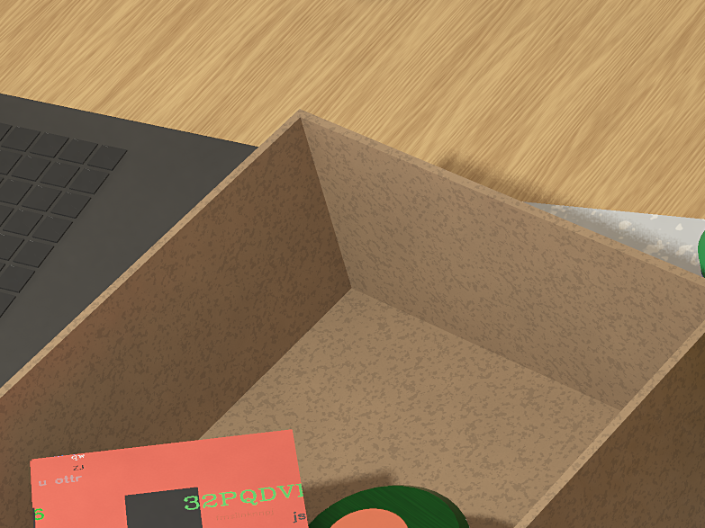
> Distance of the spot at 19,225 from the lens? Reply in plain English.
Around 1.62 m.
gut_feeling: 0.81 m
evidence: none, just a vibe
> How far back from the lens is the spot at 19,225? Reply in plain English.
The depth is 1.62 m.
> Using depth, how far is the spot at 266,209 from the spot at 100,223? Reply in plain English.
They're about 0.17 m apart.
